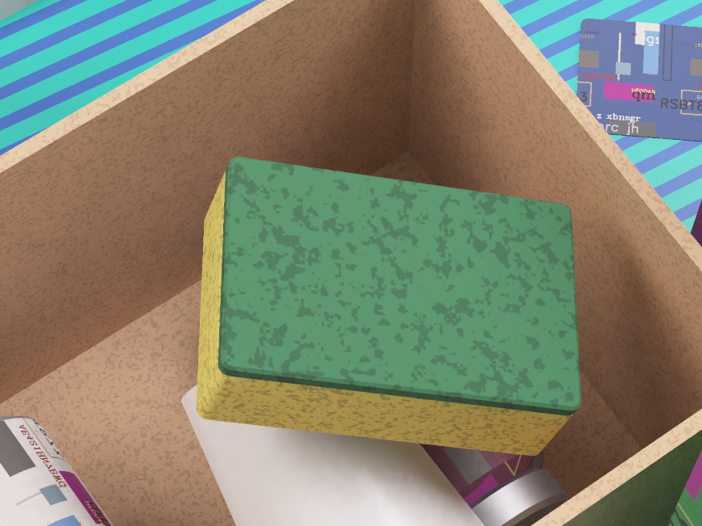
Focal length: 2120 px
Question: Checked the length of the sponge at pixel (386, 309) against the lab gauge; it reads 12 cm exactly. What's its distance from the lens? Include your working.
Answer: True span ≈ 12.0 cm (as stated)
Opposite edges: (202, 285), (577, 327)
Apparent span = sqrt((577 - 202)^2 + (327 - 285)^2) = 377 px
Distance = focal length * true span / apparent span = 2120 * 12.0 / 377 = 67.5 cm
